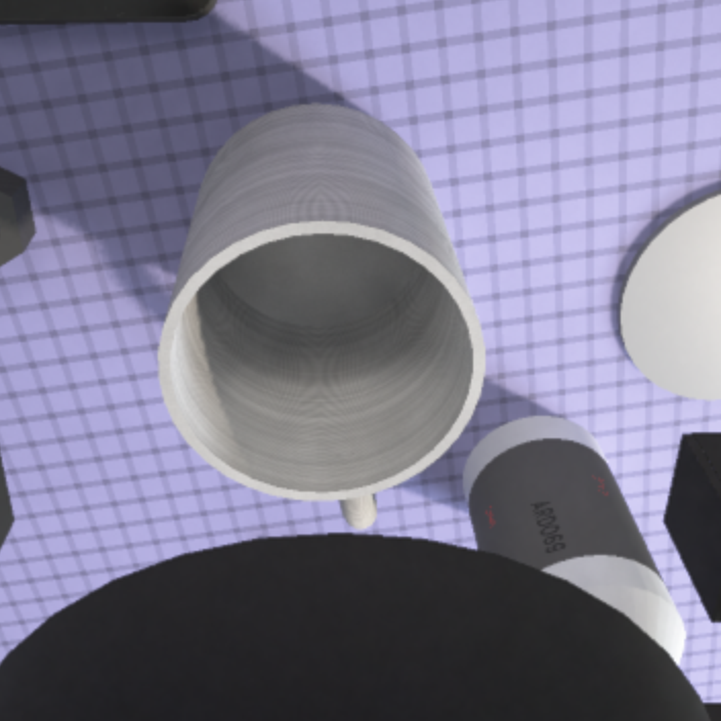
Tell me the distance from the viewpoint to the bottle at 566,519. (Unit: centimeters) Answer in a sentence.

Along the camera's viewing axis, the bottle at 566,519 is 30.3 centimeters out.

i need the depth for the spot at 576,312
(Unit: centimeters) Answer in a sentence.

In camera coordinates, the spot at 576,312 has a depth of 33.2 centimeters.

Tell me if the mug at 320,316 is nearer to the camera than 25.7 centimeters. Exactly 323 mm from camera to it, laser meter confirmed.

no

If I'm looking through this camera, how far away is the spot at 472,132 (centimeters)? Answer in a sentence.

Along the camera's viewing axis, the spot at 472,132 is 29.6 centimeters out.

